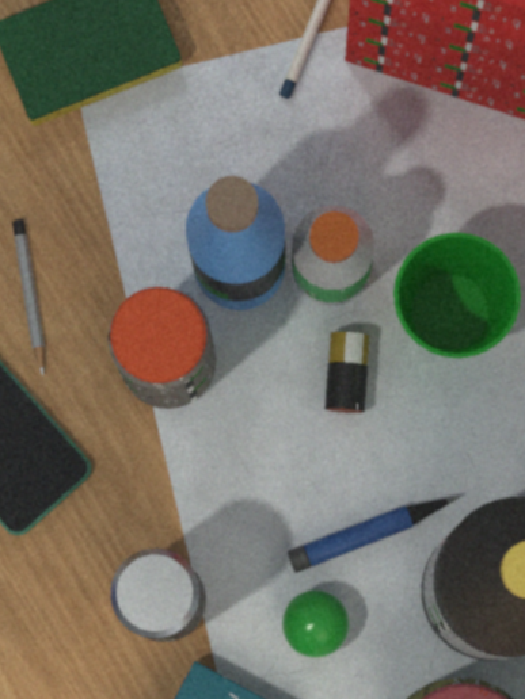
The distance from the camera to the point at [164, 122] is 1.8 metres.
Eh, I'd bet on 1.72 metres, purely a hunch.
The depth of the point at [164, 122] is 1.8 metres.
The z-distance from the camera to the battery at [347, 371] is 1.75 metres.
